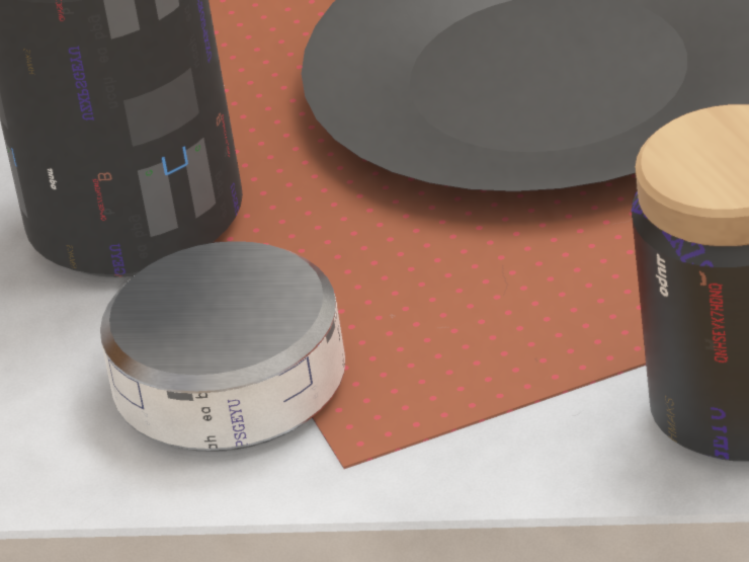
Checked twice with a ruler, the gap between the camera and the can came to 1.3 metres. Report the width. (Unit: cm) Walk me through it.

Distance from the camera ≈ 130.0 cm, as given
Edge pixels: (106, 366), (339, 327)
Size in the image = √((339 - 106)² + (366 - 327)²) = 236 px
Focal length ≈ 3600 px
Actual size = distance from the camera · size in the image / focal length = 130.0 · 236 / 3600 = 8.5 cm
